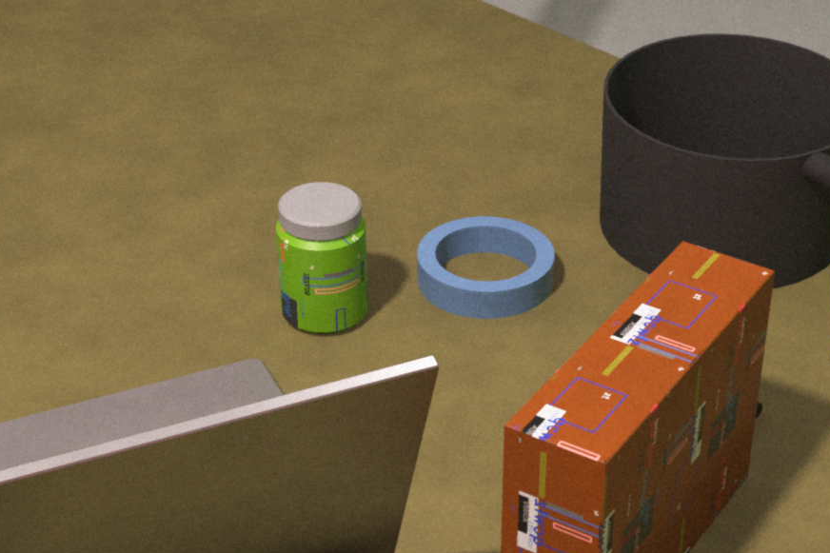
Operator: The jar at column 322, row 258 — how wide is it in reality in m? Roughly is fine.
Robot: 0.06 m
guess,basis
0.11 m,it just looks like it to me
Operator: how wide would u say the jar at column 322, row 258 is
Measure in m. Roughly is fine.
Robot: 0.06 m
